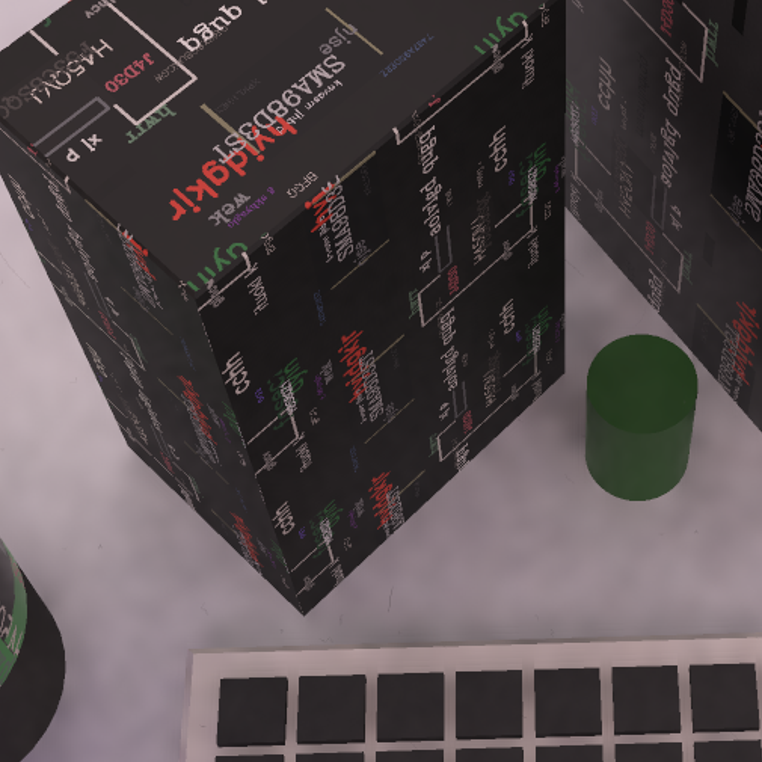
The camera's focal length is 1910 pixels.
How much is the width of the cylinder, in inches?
approx. 1 inch
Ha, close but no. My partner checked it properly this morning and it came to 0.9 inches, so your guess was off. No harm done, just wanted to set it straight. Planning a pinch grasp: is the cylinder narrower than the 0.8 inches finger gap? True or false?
false
